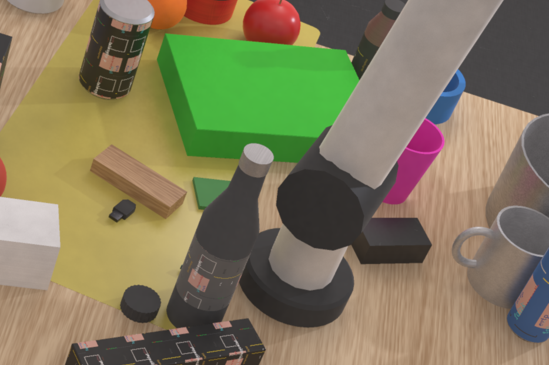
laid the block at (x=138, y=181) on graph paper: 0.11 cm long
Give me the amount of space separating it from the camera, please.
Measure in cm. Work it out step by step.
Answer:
0.11 cm can't be right, so I'll go by the picture.
Real size: about 11.1 cm
Edges: (97, 155), (178, 206)
Apparent size = sqrt((178 - 97)^2 + (206 - 155)^2) = 96 px
Focal length: about 1470 px
Depth = focal length * real size / apparent size = 1470 * 11.1 / 96 = 170.0 cm
